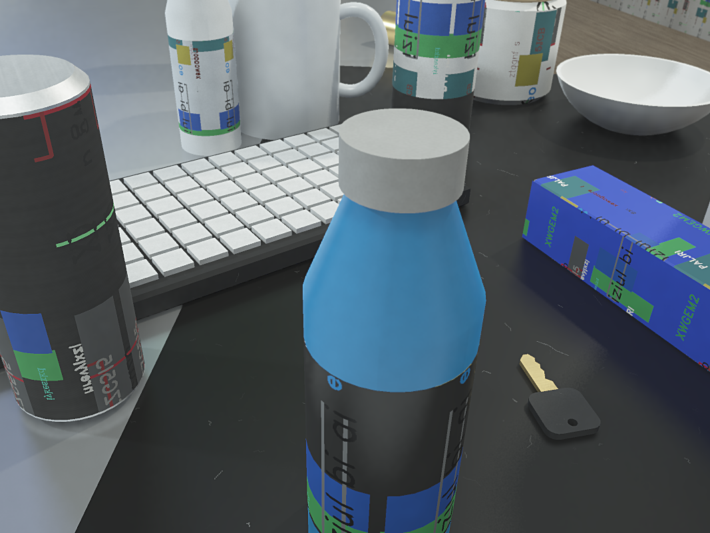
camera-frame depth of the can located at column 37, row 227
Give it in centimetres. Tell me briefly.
Estimated at 22.2 cm.
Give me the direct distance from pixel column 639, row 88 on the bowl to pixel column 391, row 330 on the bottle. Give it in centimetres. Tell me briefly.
51.2 cm
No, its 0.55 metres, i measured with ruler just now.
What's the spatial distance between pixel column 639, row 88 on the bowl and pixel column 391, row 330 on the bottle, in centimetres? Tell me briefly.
Straight line: 55 cm.
